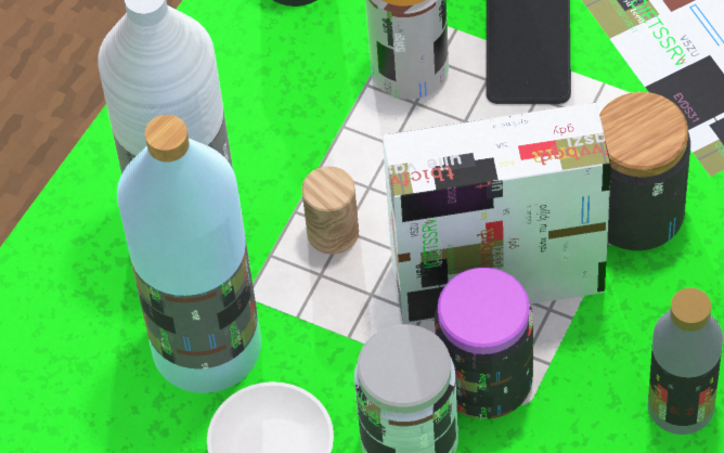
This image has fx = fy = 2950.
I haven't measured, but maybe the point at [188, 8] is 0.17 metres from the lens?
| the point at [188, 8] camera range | 2.54 metres. |
